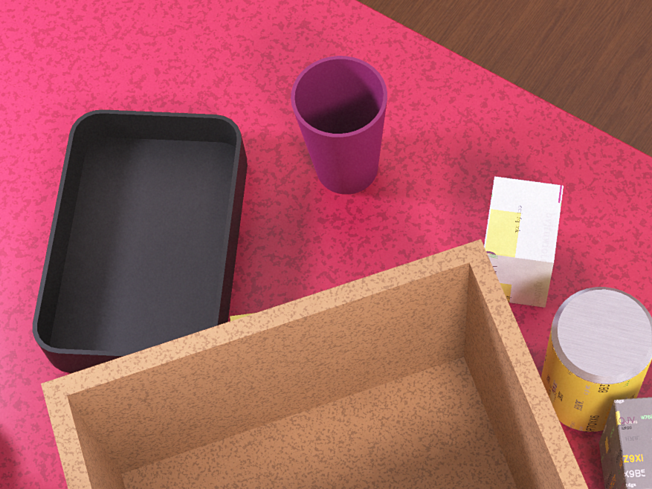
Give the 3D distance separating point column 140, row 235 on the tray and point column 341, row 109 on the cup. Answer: The distance is about 19.2 cm.
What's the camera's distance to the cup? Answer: Estimated at 109.2 cm.
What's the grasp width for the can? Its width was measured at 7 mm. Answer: About 7 cm, going by the photo. Is 7 mm a typo?
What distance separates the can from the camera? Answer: About 93.2 cm from the camera.
